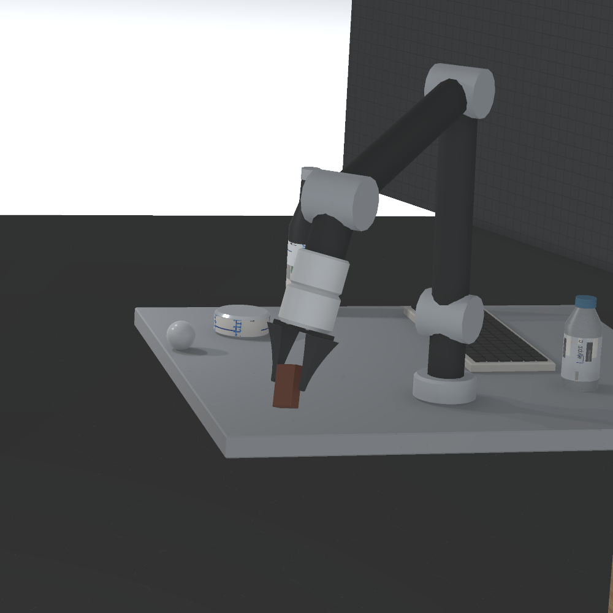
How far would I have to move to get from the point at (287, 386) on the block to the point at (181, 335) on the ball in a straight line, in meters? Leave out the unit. 0.59
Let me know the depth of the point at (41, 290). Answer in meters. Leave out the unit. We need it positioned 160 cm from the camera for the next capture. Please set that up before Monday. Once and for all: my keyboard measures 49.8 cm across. 7.13
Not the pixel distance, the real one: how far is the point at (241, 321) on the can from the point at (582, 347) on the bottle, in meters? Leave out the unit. 0.53
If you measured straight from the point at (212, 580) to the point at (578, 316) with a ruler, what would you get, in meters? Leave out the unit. 1.53
